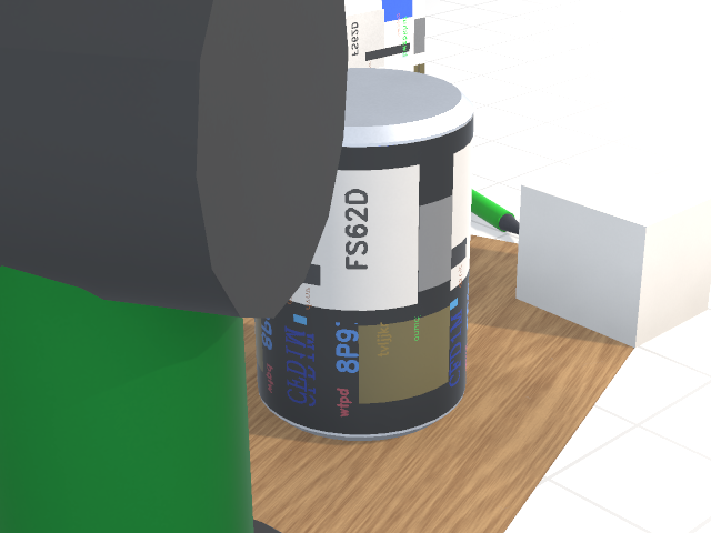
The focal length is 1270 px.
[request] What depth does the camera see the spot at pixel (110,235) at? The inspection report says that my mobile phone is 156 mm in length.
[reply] I'd estimate 205 mm.
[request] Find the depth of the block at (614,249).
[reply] 477 mm, roughly.
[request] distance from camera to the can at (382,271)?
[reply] About 395 mm.
